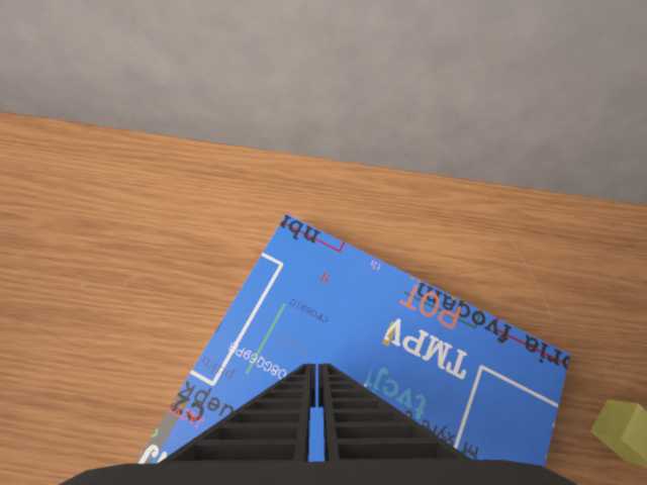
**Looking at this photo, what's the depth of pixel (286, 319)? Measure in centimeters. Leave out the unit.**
16.4

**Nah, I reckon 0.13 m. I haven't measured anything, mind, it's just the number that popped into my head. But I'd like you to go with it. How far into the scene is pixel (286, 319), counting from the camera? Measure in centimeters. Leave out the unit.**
16.4

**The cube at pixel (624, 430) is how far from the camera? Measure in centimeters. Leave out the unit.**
15.3

